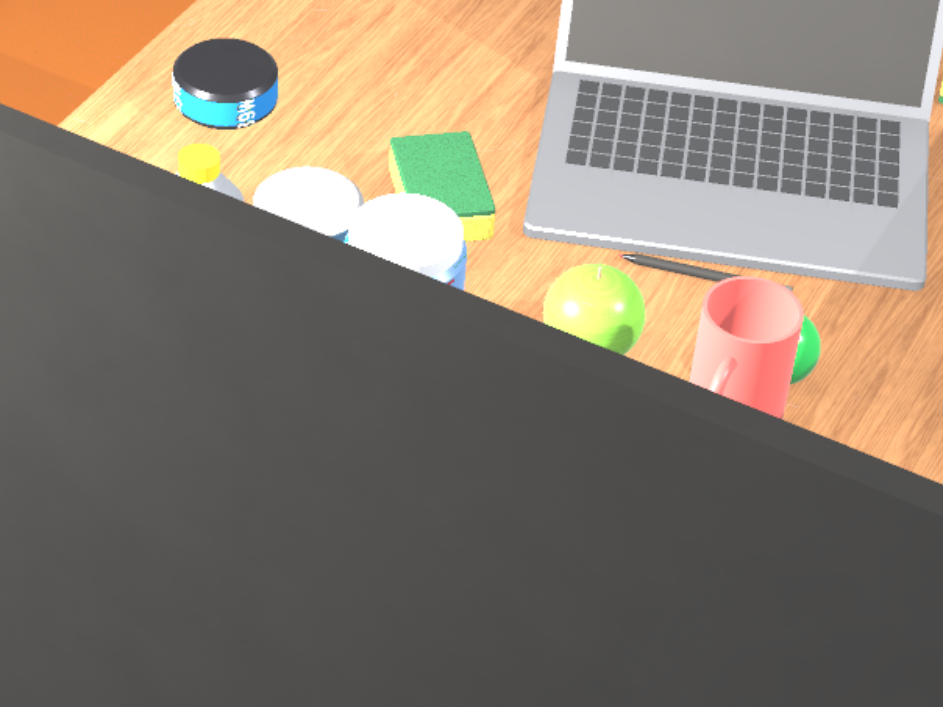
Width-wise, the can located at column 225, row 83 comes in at 0.08 m.
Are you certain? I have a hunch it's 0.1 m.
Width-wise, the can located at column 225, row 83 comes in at 0.08 m.
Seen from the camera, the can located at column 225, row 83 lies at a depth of 2.07 m.
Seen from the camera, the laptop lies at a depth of 2.09 m.
